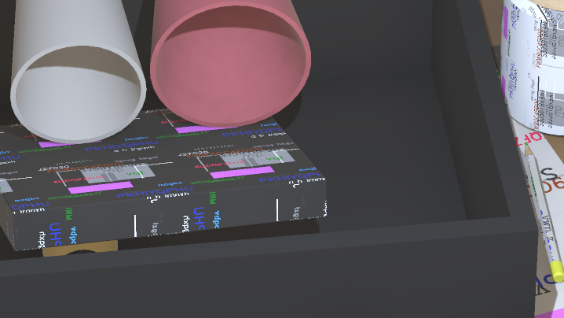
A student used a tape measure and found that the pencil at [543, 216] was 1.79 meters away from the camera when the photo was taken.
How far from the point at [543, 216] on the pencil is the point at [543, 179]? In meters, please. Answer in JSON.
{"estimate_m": 0.04}
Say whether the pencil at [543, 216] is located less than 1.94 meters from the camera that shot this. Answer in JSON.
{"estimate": true}
